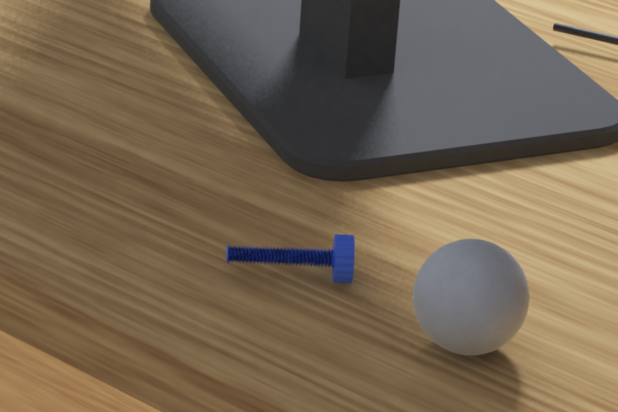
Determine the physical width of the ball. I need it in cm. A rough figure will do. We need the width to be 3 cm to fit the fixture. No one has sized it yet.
It's about 4 cm across.
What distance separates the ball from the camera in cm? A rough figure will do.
The camera is 86 cm from the ball.
